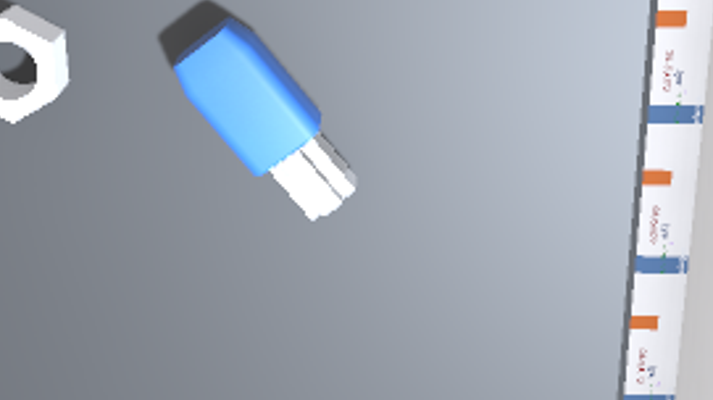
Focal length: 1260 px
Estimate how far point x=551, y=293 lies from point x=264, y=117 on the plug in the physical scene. 7.7cm.
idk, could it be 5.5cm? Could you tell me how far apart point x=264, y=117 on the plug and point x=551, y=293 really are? 7.7cm.
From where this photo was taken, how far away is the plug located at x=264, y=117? 25cm.
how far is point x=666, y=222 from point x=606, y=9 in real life 96.4cm.
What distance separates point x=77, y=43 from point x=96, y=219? 4cm.
